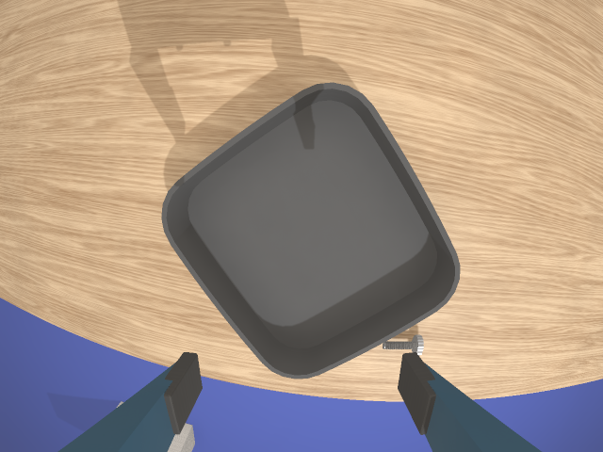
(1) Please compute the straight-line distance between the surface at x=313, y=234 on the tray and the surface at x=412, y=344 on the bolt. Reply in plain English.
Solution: roughly 13.5 cm
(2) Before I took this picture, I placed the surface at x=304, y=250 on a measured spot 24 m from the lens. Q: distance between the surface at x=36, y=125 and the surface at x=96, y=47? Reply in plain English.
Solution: They're about 11.5 cm apart.
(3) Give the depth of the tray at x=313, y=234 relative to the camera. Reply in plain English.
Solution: Its depth is about 24.2 cm.
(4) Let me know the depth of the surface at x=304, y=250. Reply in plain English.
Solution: That 24 m doesn't fit this picture. I'd estimate 24.5 cm.
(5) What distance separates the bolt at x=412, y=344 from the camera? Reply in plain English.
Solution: Roughly 24.9 cm.
